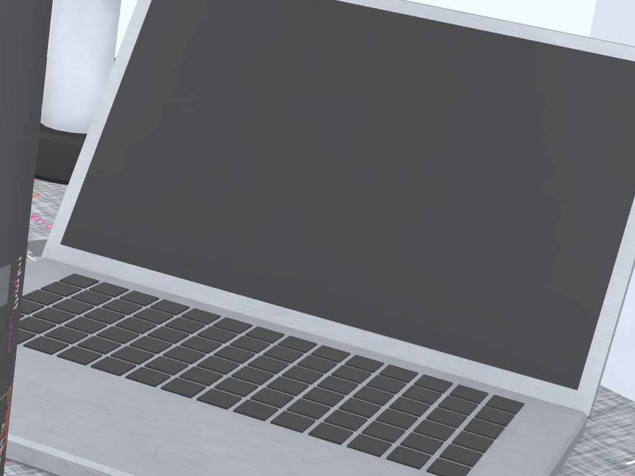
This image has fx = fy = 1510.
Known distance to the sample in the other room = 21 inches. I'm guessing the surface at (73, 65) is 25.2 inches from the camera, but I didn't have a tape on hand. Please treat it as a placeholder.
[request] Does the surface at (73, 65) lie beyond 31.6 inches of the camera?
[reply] Yes.
